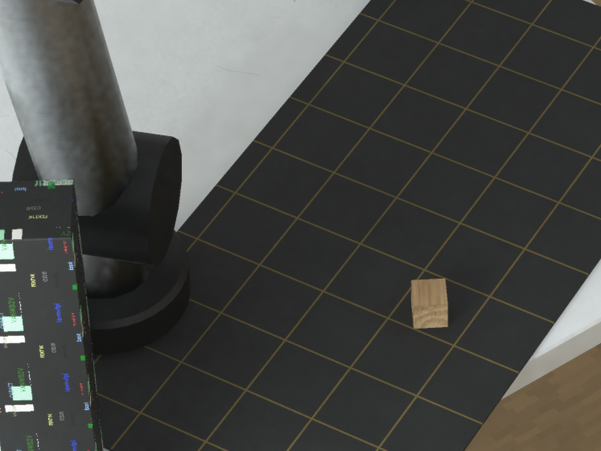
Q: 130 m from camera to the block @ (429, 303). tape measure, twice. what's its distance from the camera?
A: It looks closer to 2.42 m, so I'd double-check that 130 m.
